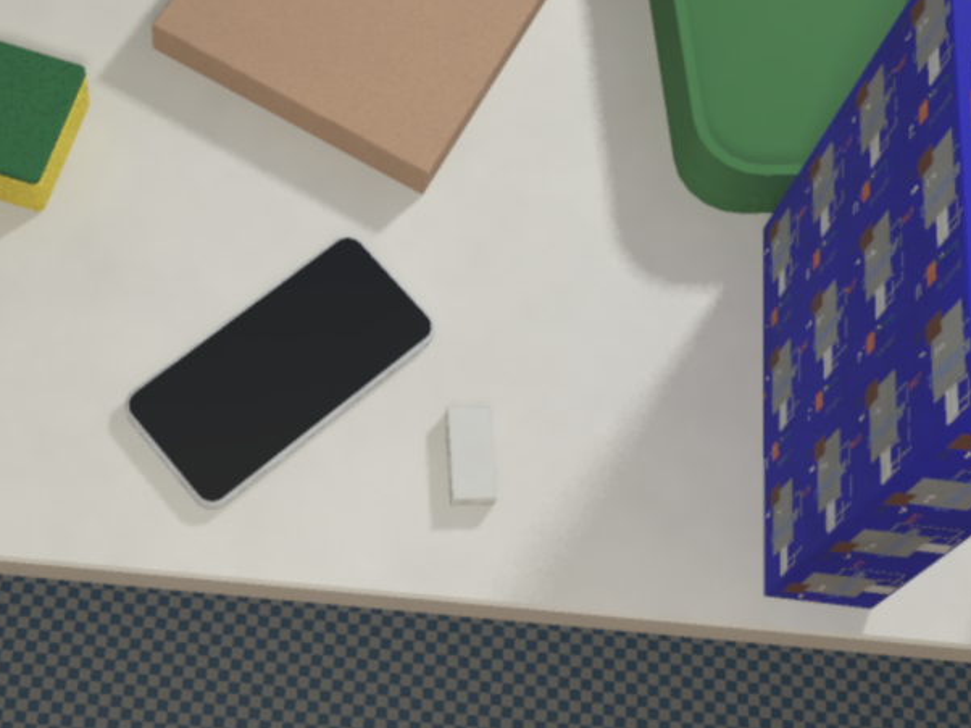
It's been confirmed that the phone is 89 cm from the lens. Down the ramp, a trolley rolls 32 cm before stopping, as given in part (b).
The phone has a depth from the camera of 89 cm.
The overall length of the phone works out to 15 cm.
